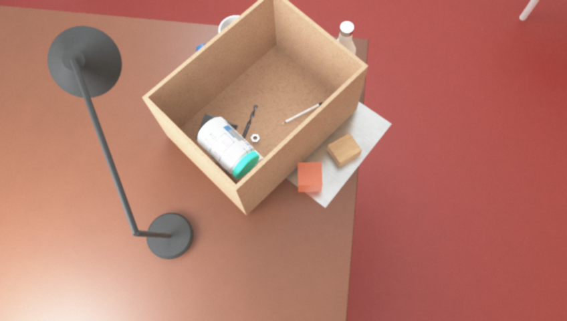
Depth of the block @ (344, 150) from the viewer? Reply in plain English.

It's roughly 1201 mm from the lens.

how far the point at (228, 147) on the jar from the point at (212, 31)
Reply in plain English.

I'd say 501 mm.

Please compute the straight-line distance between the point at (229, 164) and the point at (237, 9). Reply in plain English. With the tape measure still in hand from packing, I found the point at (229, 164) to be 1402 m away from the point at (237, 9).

Roughly 1402 mm. The 1402 m figure must have the wrong number or unit.

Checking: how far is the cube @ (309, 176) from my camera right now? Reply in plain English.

It's roughly 1157 mm from the lens.

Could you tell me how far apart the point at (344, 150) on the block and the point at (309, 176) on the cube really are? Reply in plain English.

About 118 mm, straight-line.

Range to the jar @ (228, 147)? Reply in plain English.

Its depth is about 1007 mm.

